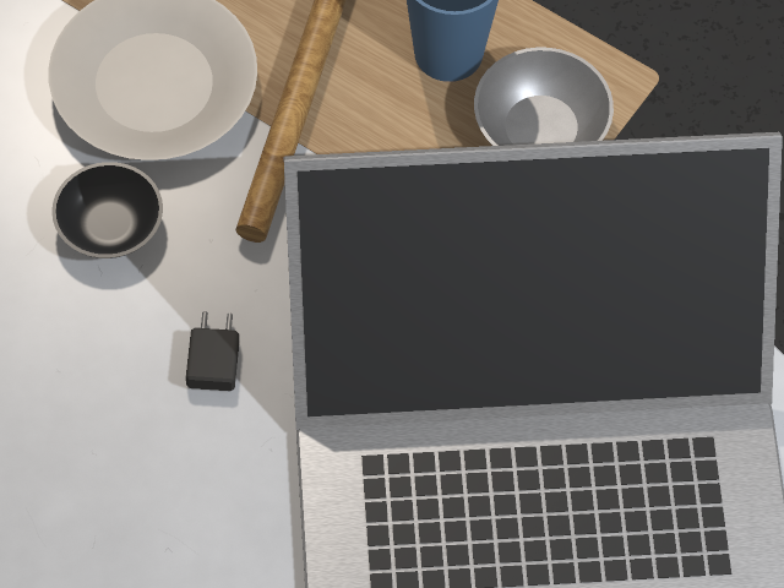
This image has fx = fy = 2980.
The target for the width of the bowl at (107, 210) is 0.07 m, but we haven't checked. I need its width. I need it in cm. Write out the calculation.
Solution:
Depth ≈ 230.3 cm
Edges: (71, 245), (144, 173)
Size in the image = √((144 − 71)² + (245 − 173)²) = 103 px
True size = depth × size in the image ÷ focal length = 230.3 × 103 ÷ 2980 = 8.0 cm
